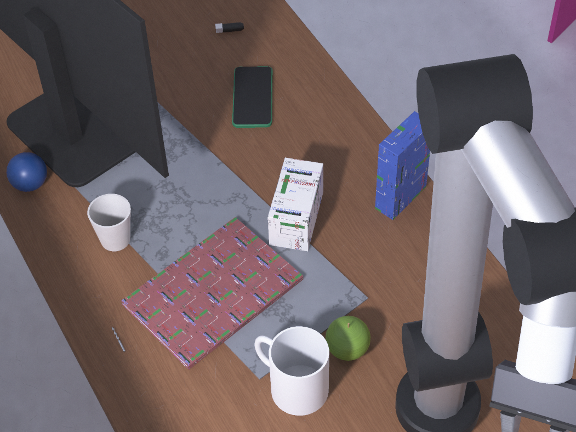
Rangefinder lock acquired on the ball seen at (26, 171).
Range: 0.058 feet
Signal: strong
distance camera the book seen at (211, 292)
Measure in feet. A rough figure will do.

6 feet

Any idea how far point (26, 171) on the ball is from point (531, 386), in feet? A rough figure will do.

3 feet

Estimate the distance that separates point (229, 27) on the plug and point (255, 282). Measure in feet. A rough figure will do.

2 feet

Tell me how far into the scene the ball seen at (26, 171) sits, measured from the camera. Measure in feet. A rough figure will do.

0.058 feet can't be right. It looks like about 7 feet.

